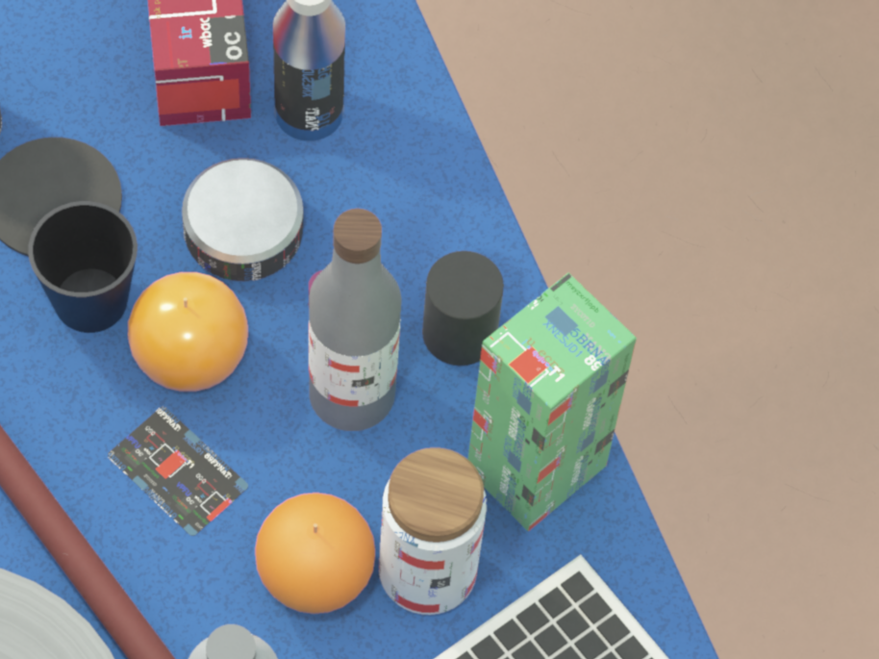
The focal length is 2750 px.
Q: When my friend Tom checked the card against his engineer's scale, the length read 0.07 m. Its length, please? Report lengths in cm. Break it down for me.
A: Actual size = 7.0 cm (given)
Answer: 7.0 cm
